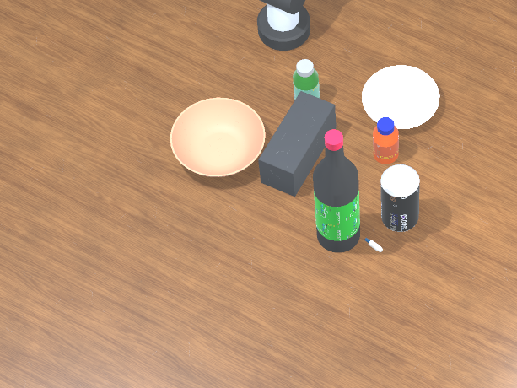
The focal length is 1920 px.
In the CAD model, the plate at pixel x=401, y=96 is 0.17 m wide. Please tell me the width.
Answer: Using the given value, 0.17 m.
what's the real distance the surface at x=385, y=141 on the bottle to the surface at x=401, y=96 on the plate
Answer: It comes to 0.2 m.
